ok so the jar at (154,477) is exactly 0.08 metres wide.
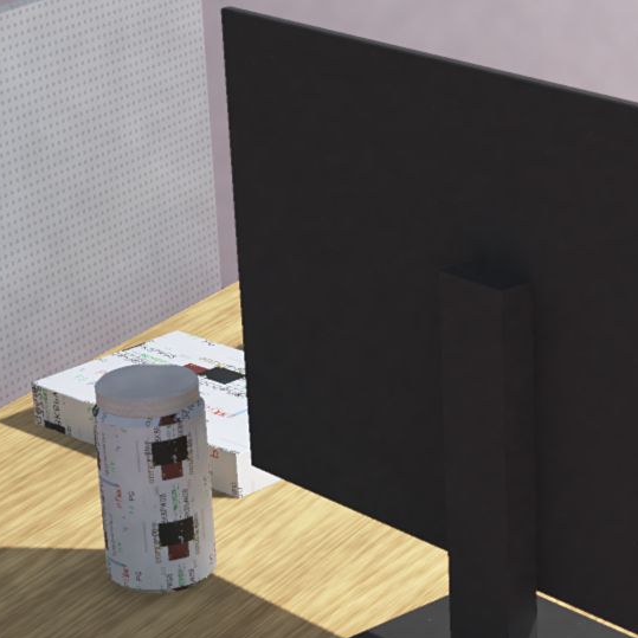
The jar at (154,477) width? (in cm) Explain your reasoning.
Actual span: about 8.0 cm, as given
So the width is 8.0 cm.
